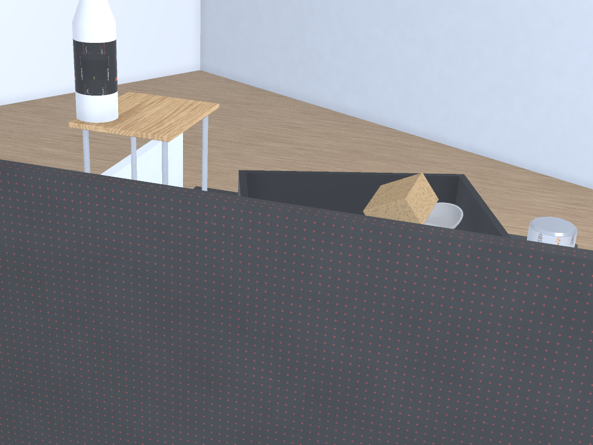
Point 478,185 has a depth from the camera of 3.9 m.
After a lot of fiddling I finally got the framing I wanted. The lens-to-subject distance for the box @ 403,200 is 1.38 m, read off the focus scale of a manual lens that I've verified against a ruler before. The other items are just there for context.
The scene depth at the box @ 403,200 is 1.38 m.
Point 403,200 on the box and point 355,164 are 2.7 m apart.
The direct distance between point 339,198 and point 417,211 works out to 0.22 m.
